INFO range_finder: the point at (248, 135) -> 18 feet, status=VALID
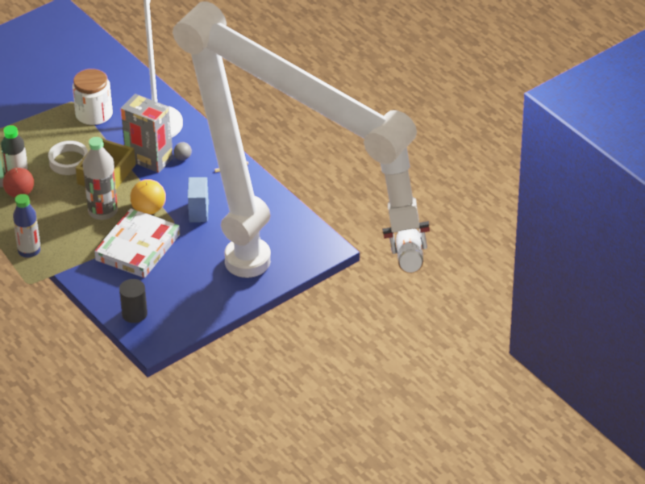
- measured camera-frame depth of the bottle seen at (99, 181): 14 feet.
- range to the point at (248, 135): 18 feet.
